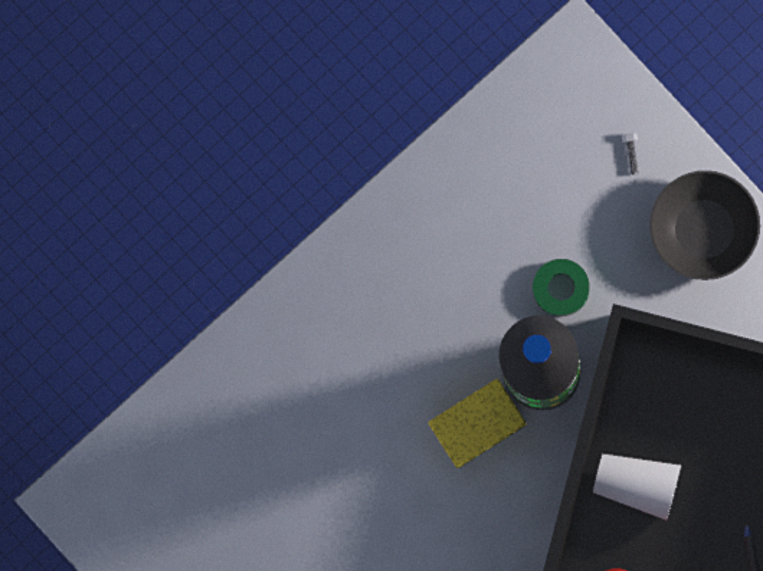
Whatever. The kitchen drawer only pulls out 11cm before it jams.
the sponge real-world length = 9cm
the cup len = 9cm
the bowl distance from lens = 492cm
